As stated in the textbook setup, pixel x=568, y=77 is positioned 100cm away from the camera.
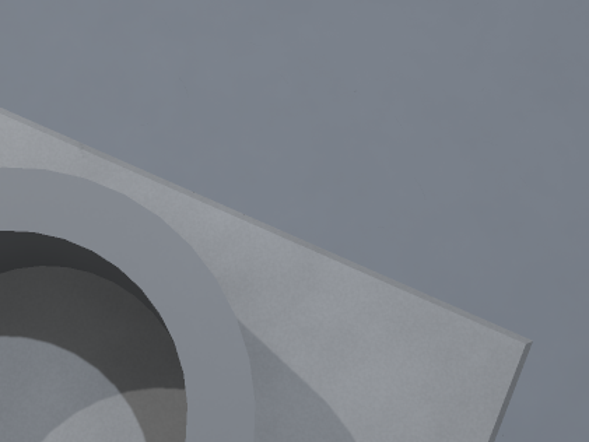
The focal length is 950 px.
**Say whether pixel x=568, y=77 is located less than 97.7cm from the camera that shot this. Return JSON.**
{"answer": false}

